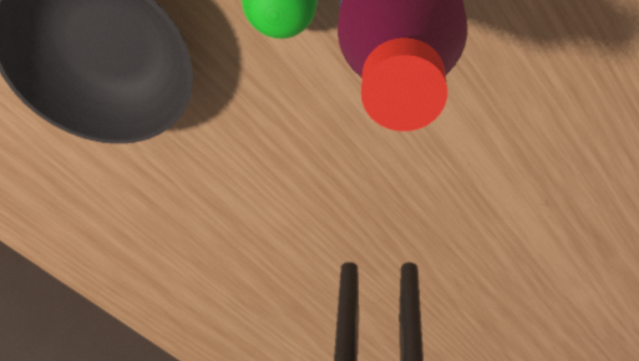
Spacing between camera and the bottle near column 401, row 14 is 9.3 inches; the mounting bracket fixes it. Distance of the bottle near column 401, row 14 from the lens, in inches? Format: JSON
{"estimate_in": 9.3}
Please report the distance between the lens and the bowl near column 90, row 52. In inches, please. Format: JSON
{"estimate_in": 15.9}
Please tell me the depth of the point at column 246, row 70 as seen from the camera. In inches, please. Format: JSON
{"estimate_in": 16}
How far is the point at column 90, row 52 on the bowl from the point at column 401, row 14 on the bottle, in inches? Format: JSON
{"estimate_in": 9.3}
